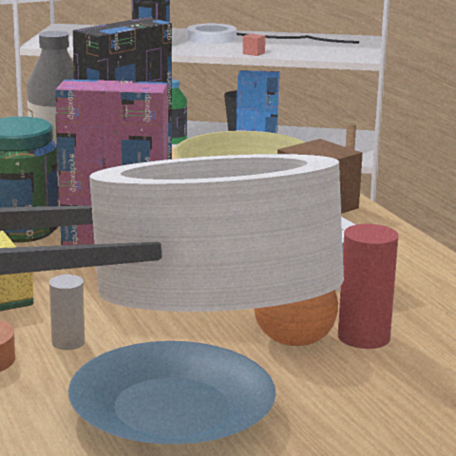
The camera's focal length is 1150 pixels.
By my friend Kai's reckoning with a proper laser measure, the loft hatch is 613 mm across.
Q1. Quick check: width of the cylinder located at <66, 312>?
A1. Around 26 mm

